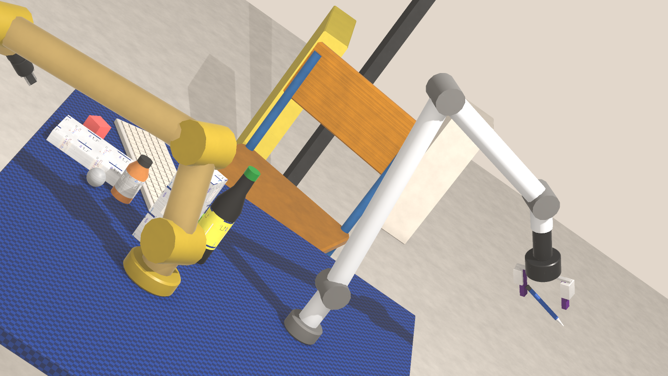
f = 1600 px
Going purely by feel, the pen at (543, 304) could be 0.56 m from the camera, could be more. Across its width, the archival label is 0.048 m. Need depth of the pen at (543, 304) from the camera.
3.47 m.
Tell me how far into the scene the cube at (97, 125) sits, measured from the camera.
3.48 m.
